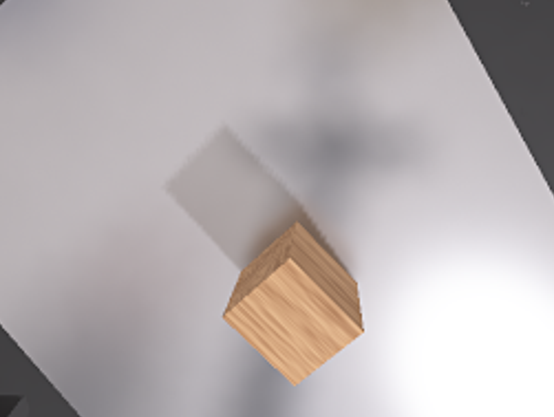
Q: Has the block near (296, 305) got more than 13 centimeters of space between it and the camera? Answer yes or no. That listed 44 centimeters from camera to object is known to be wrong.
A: Yes
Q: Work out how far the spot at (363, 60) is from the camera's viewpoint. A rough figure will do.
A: Somewhere near 23 centimeters.
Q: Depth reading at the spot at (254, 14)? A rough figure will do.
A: The depth is 22 centimeters.
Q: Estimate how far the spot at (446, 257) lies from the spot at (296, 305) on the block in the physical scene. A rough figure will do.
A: About 9 centimeters, straight-line.
